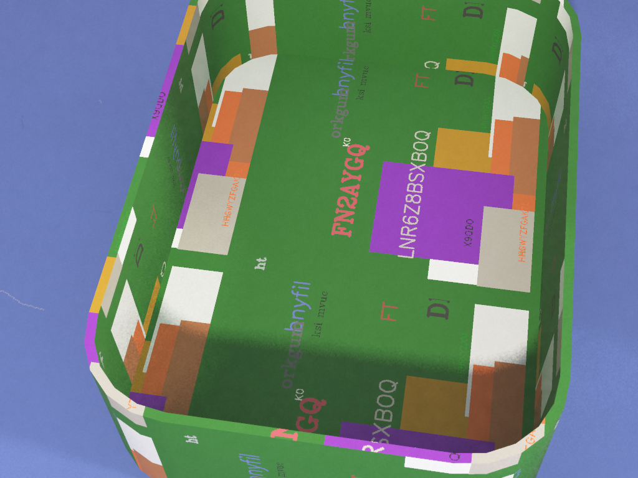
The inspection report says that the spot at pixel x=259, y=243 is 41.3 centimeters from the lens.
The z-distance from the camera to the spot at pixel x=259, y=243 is 41.3 centimeters.
